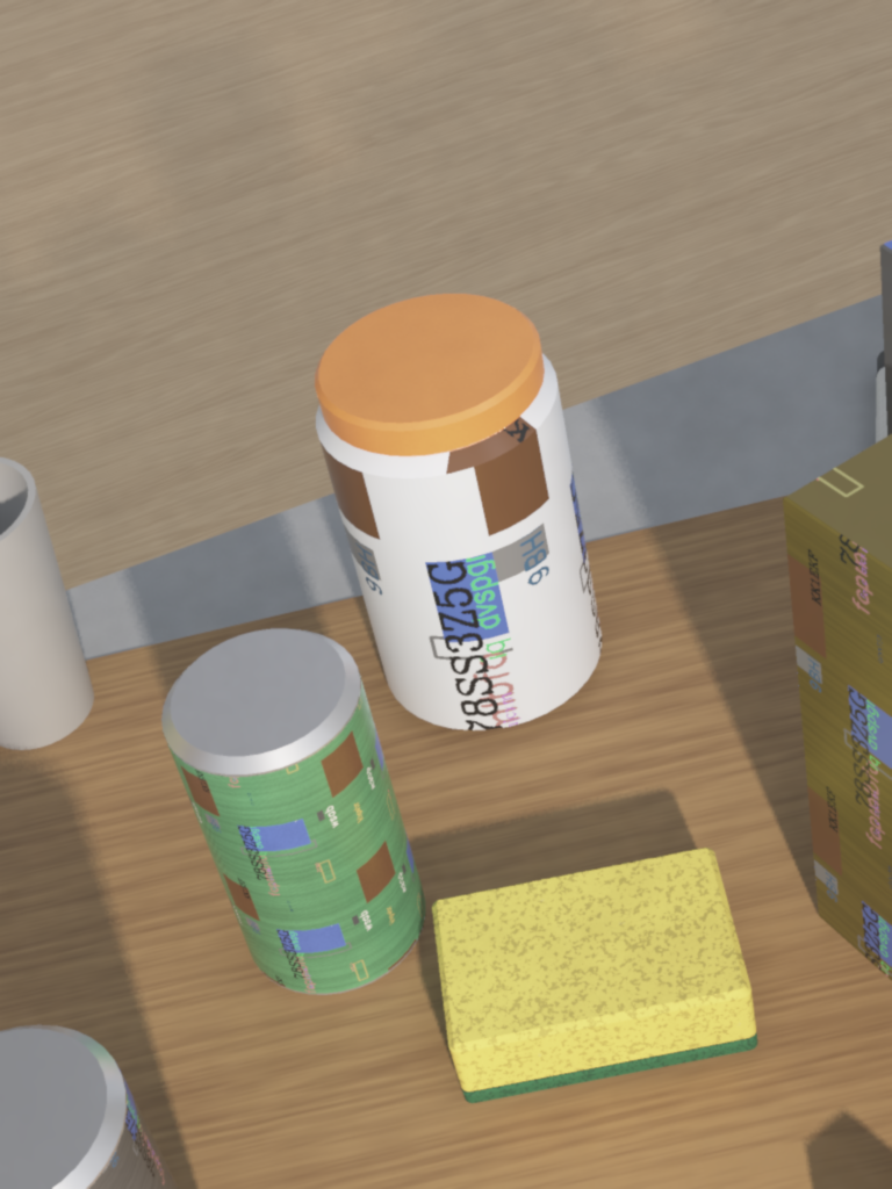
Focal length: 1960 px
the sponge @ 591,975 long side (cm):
10
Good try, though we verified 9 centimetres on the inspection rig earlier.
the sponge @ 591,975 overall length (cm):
9
